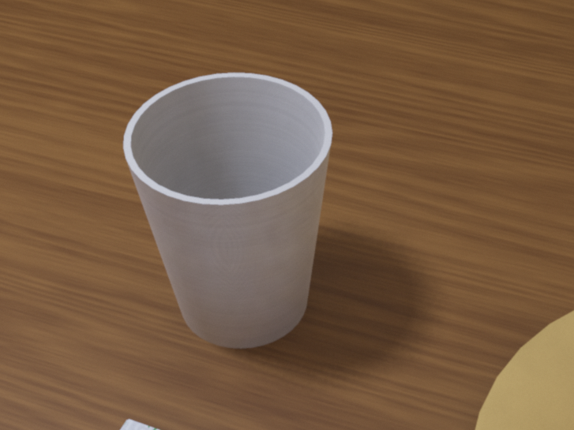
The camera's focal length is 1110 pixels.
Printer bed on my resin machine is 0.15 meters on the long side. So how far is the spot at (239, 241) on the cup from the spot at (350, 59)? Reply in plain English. As the crow flies, the spot at (239, 241) on the cup to the spot at (350, 59) is 0.258 meters.
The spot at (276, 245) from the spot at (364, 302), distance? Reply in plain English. The straight-line distance between the spot at (276, 245) and the spot at (364, 302) is 0.087 meters.
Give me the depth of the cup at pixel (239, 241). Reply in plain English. Measured from the camera, the cup at pixel (239, 241) is 0.456 meters away.
